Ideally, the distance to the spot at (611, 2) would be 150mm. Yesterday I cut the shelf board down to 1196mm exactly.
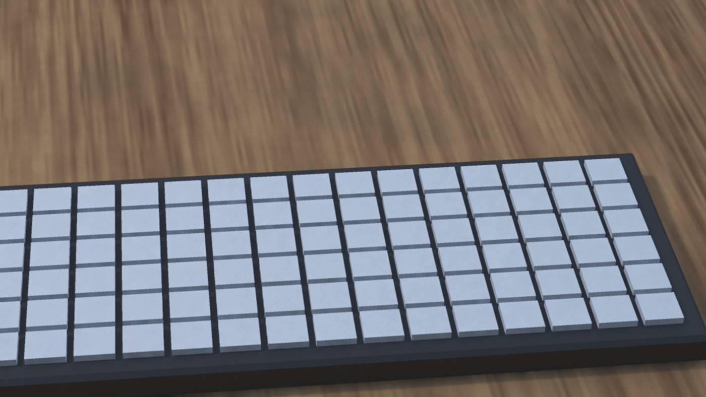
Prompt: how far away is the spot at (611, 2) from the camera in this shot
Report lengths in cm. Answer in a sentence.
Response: Seen from the camera, the spot at (611, 2) lies at a depth of 92 cm.

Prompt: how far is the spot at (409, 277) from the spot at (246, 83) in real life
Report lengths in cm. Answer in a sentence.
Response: As the crow flies, the spot at (246, 83) to the spot at (409, 277) is 18.5 cm.

